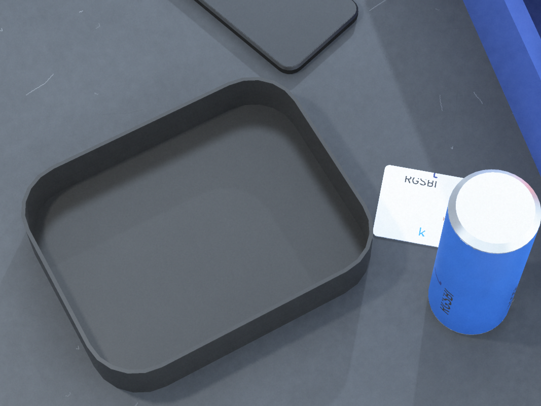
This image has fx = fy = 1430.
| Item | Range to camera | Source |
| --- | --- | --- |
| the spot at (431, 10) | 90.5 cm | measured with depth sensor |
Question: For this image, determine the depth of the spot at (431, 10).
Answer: 90.5 cm

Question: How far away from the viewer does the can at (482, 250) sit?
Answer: 70.5 cm

